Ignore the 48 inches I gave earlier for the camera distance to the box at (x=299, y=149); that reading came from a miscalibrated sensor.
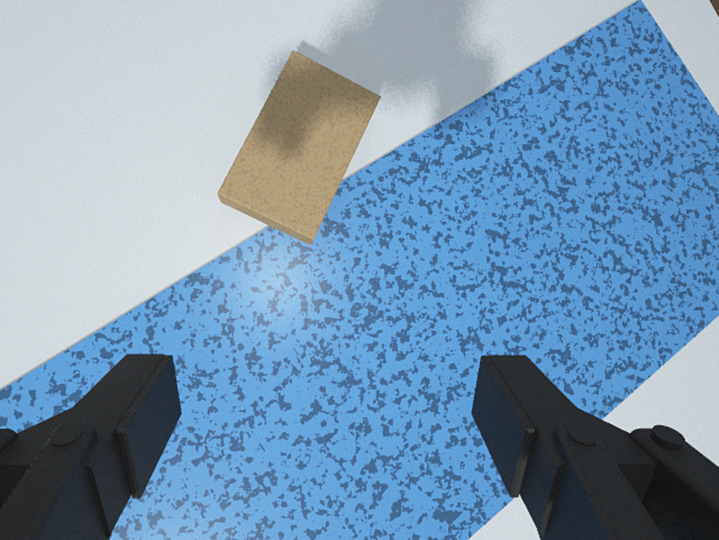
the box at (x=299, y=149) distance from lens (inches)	9.3
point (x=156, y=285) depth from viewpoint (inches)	9
